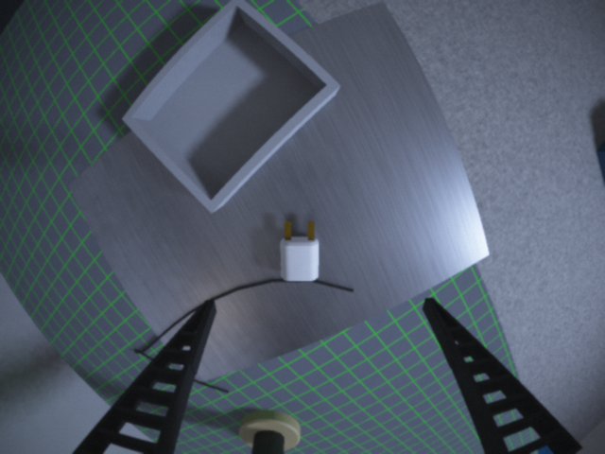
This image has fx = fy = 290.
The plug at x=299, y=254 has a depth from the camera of 27.2 cm.
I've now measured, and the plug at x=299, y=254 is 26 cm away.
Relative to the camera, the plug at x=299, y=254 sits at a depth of 26 cm.
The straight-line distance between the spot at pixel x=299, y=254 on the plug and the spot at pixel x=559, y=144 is 135.2 cm.
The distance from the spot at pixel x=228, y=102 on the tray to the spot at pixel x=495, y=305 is 133.1 cm.
